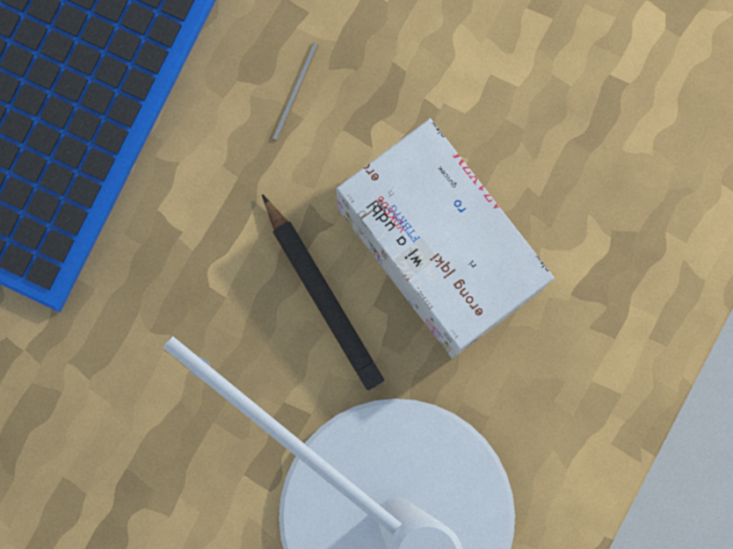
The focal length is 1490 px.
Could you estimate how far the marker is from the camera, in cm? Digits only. 92.5
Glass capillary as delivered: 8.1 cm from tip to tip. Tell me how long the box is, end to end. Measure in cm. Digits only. 12
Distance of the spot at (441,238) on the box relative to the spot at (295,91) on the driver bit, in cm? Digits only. 15.5
